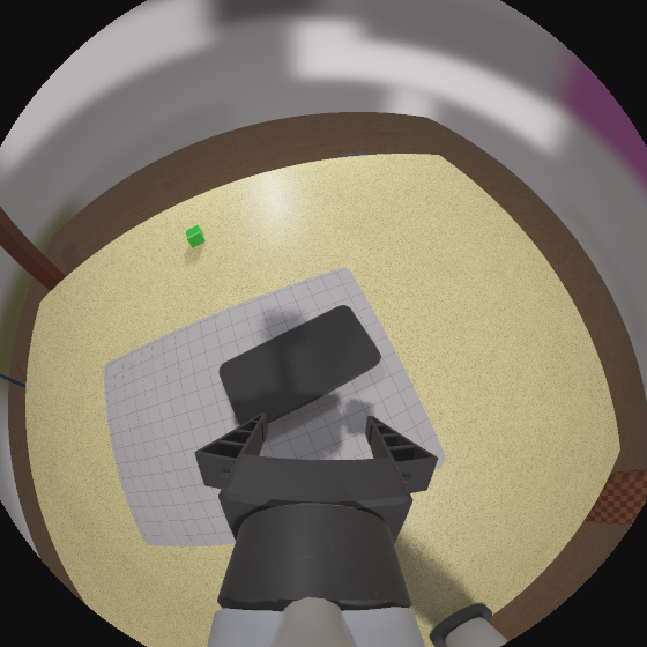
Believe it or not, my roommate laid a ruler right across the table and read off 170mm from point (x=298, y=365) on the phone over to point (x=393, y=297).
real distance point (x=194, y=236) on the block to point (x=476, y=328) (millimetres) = 513
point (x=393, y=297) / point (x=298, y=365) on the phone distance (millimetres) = 170
